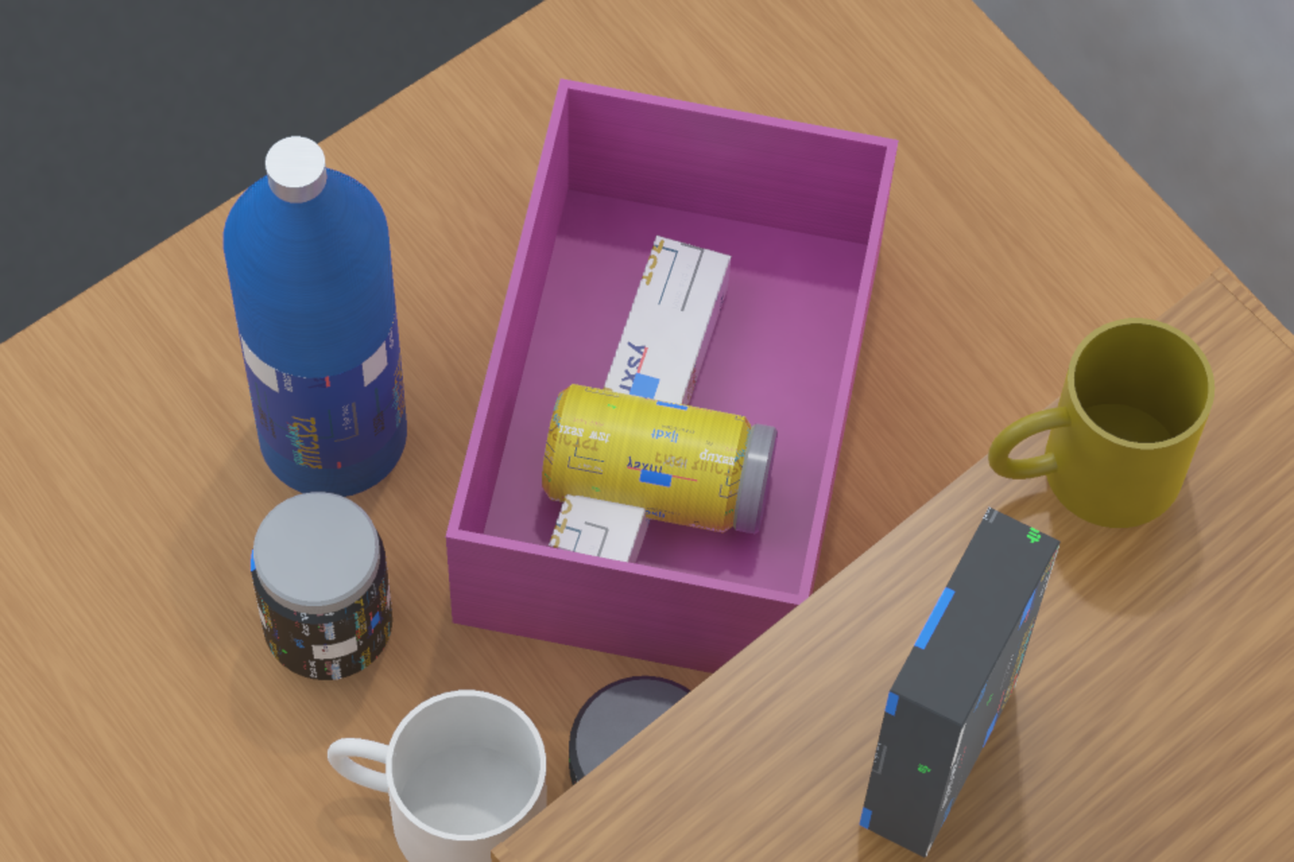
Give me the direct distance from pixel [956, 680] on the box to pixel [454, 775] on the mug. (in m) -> About 0.52 m
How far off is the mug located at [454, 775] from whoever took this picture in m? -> About 1.92 m
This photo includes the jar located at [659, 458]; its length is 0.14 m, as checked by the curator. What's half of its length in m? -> 0.07 m
